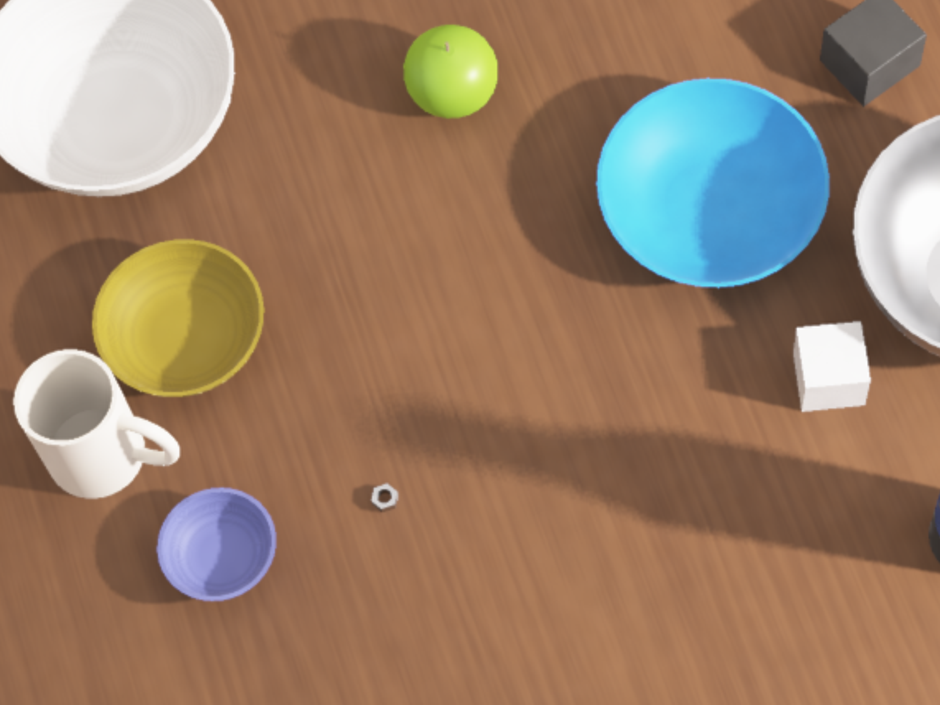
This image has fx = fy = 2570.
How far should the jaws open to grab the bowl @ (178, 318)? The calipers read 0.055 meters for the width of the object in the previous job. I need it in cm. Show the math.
Distance ≈ 180.0 cm
Opposite edges: (93, 317), (262, 317)
Apparent size = 262 − 93 = 169 px
Real size = distance × apparent size / focal length = 180.0 × 169 / 2570 = 11.8 cm
